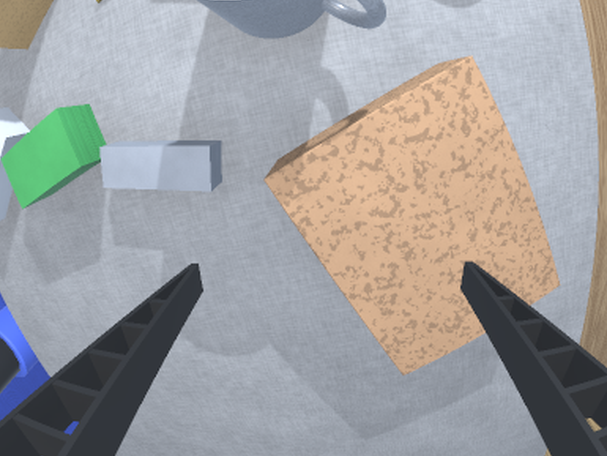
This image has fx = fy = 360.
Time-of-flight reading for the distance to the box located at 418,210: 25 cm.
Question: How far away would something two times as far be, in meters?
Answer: 0.5 m

